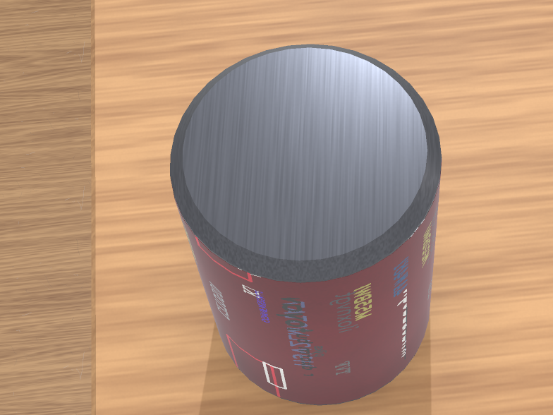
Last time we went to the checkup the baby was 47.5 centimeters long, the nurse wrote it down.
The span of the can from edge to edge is 7.1 centimeters.
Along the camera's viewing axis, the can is 32.1 centimeters out.
